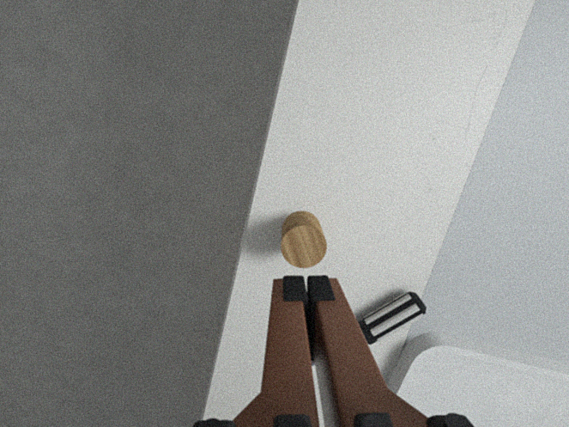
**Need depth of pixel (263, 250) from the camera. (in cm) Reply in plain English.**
Looks like 21.8 cm.

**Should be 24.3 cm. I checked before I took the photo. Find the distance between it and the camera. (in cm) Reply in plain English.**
The camera is 24.3 cm from pixel (263, 250).

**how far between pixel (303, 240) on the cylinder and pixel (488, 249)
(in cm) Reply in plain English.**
Straight line: 16.2 cm.

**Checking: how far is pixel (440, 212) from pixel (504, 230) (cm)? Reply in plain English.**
5.6 cm

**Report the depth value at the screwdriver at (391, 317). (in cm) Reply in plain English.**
The camera is 23.7 cm from the screwdriver at (391, 317).

